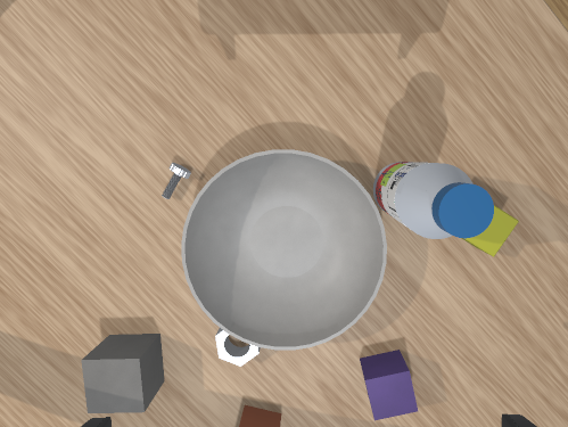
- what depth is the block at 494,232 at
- About 33.7cm
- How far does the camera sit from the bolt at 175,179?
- About 37.3cm
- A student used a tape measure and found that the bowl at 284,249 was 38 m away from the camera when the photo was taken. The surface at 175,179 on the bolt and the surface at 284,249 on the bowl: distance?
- About 11.9cm
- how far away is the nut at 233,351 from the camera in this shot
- About 39.3cm
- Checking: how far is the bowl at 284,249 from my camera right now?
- I think there's been a mix-up: it looks like 38.4cm, not 38 m.
